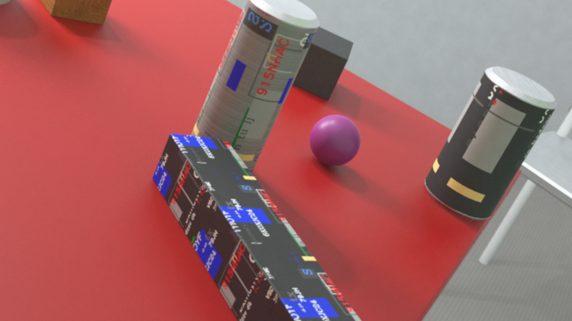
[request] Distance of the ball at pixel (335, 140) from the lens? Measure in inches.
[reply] 28.1 in
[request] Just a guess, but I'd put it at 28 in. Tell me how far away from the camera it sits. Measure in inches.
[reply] 28.1 in
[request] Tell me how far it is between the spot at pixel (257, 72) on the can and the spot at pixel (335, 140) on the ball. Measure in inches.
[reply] 5.3 in
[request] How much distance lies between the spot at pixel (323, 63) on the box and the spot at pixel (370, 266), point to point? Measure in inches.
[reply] 11.6 in
